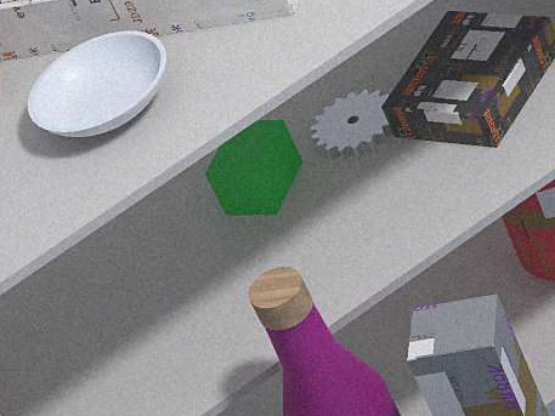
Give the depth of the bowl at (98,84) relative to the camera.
Approx. 1.253 meters.

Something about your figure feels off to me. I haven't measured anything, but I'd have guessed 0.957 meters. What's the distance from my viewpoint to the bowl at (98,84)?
Approx. 1.253 meters.

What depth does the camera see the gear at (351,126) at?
Approx. 1.392 meters.

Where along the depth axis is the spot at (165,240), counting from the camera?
Approx. 1.389 meters.

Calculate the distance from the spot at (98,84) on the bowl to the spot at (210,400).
Approx. 0.185 meters.

